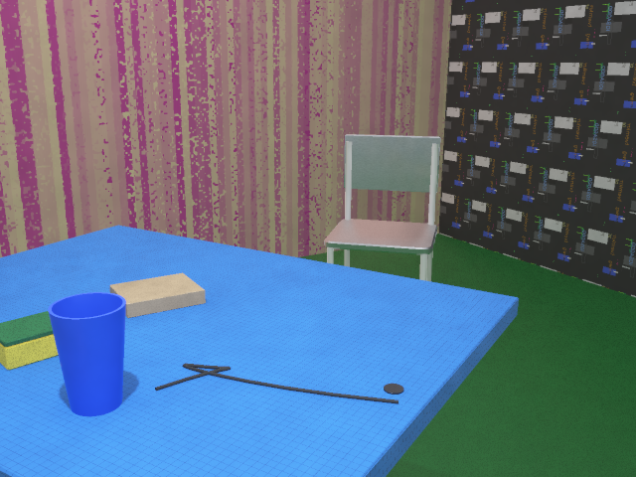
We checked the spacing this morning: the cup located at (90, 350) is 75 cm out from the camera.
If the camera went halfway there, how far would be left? 37.5 cm.
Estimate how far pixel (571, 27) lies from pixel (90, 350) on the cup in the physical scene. Roughly 422.1 cm.
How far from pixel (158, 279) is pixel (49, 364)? Roughly 30.7 cm.
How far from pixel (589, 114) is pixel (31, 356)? Roughly 403.6 cm.
